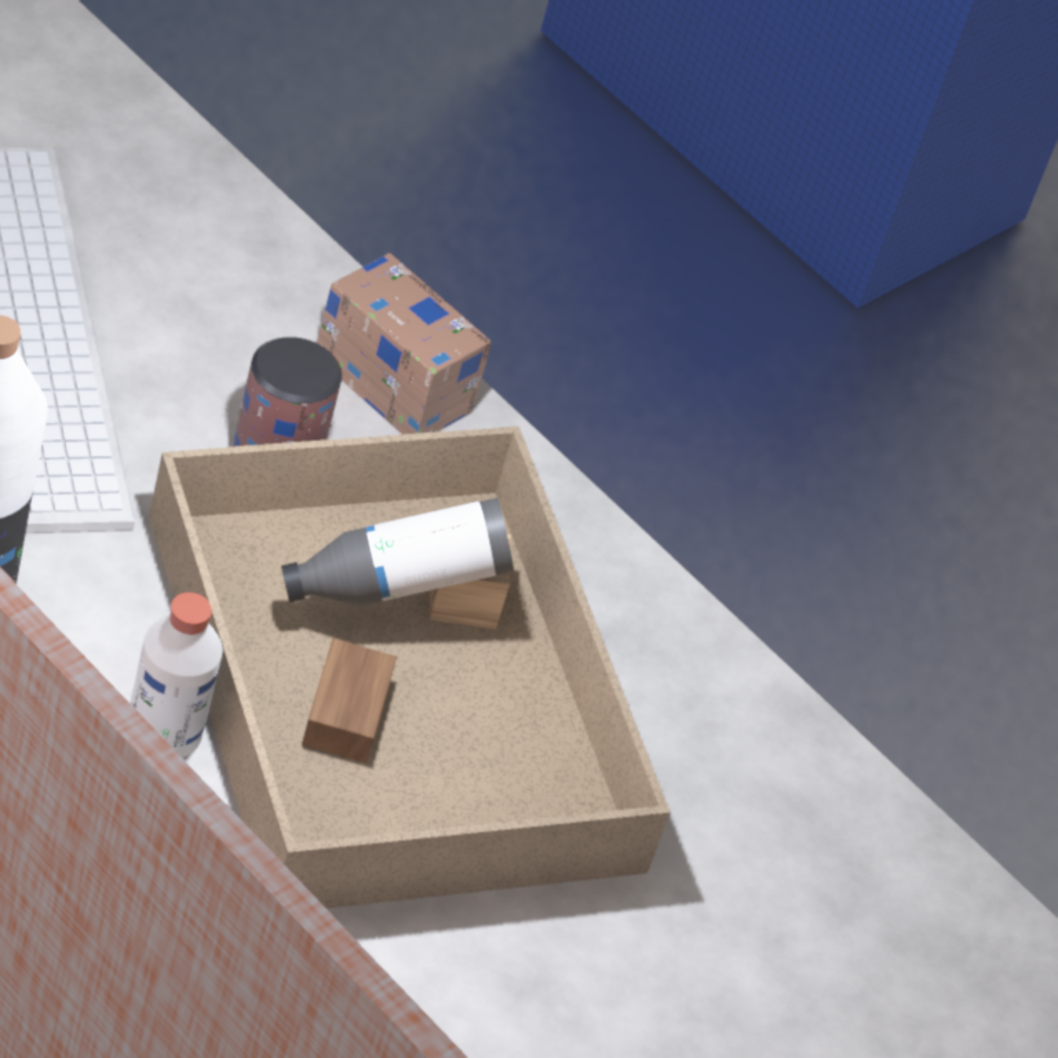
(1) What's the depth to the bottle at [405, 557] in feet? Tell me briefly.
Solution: Roughly 10.4 ft.
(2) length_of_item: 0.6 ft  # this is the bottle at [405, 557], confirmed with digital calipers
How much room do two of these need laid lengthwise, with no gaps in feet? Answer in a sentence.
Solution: Going by the figure you gave, it's 1.2 ft.
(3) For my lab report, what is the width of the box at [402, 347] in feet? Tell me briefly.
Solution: 0.4 ft wide.
